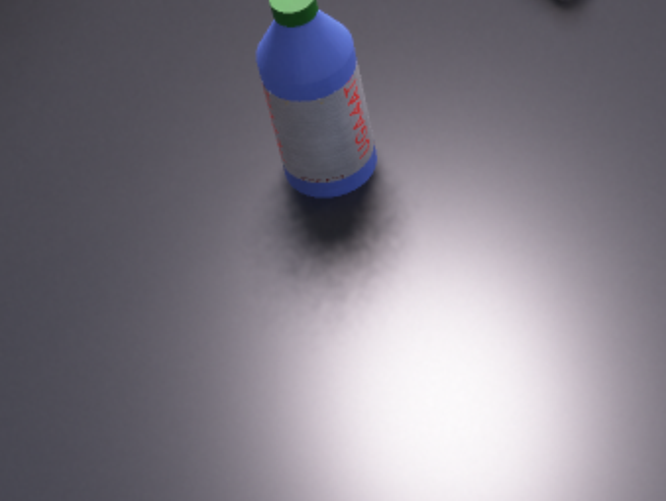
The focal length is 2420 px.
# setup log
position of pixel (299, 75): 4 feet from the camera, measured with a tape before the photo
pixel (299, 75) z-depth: 4 feet
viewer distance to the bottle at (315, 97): 4 feet
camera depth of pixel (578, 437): 3.8 feet
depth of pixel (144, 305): 4.1 feet
